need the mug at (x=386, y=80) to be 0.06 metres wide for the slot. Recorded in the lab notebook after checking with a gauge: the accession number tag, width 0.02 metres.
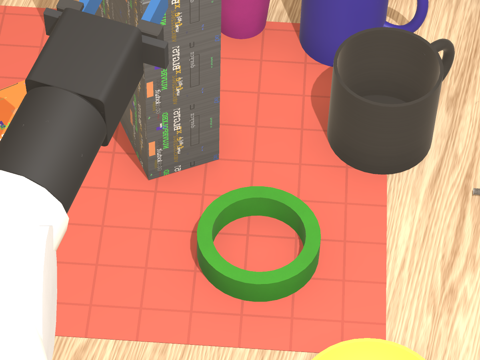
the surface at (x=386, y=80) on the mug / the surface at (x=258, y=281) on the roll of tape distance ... 0.25 metres.
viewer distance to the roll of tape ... 1.26 metres.
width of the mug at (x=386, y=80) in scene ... 0.09 metres.
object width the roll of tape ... 0.1 metres.
